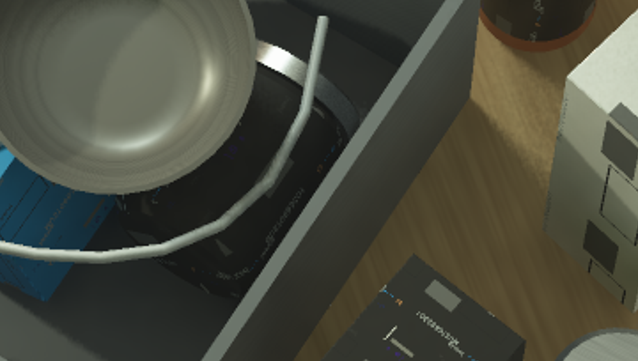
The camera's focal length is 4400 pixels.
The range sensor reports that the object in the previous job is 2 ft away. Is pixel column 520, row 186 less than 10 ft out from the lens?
Yes
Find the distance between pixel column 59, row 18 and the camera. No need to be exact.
7 ft
